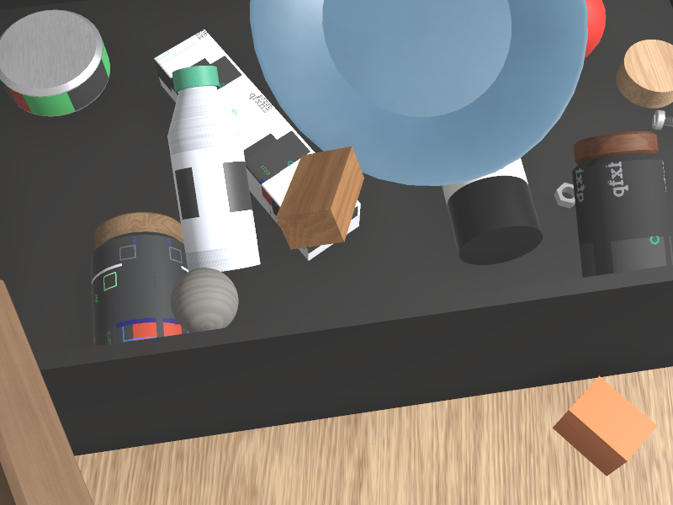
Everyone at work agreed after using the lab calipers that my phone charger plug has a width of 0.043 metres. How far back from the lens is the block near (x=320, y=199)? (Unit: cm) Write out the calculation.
Physical size ≈ 4.2 cm
Opposite edges: (288, 187), (354, 208)
Apparent size = √((354 − 288)² + (208 − 187)²) = 69 px
Focal length ≈ 870 px
Distance = focal length × physical size / apparent size = 870 × 4.2 / 69 = 53.0 cm
